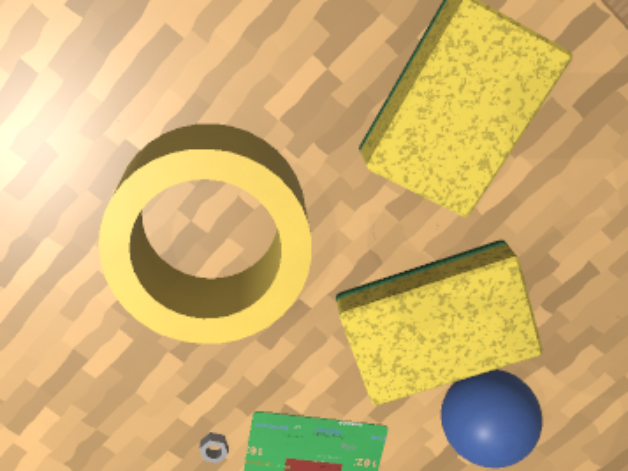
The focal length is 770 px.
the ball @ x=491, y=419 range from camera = 43 cm
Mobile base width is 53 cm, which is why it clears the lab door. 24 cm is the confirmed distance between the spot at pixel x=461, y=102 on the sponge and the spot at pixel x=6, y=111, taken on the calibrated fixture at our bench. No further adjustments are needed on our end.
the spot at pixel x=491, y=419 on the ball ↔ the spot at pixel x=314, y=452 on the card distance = 13 cm
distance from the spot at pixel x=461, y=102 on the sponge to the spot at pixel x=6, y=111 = 24 cm
